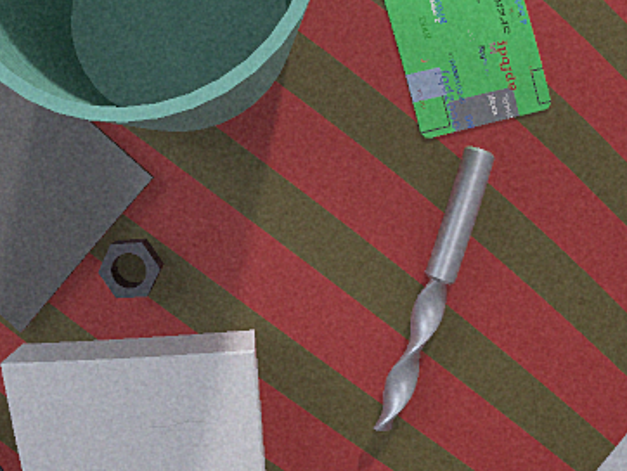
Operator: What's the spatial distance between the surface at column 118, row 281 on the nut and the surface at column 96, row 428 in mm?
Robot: The distance is about 53mm.
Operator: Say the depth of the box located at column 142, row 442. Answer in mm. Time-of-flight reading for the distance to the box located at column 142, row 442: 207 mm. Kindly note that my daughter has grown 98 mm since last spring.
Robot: You said it's 207mm.
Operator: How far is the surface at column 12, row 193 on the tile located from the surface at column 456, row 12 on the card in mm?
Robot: I get 174mm.
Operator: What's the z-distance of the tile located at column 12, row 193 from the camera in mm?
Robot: The camera is 210mm from the tile located at column 12, row 193.
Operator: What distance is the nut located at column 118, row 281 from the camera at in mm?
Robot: The depth is 216mm.
